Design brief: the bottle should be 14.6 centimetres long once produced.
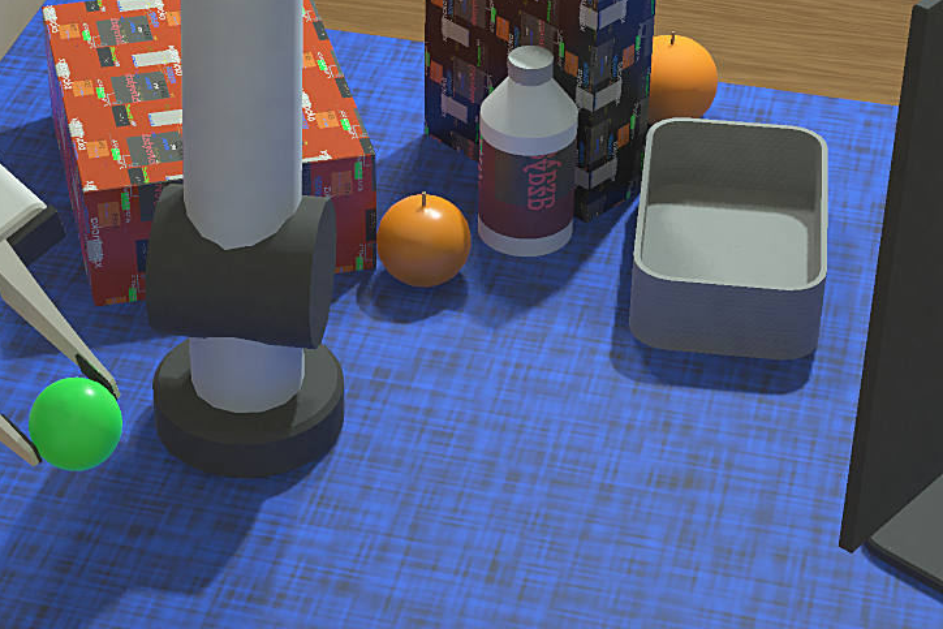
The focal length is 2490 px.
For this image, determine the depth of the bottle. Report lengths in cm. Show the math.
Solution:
Actual size: about 14.9 cm
Endpoints: (523, 256), (532, 46)
Size in pixels = sqrt((532 - 523)^2 + (256 - 46)^2) = 210 px
Distance from the camera = focal length * actual size / size in pixels = 2490 * 14.9 / 210 = 176.7 cm
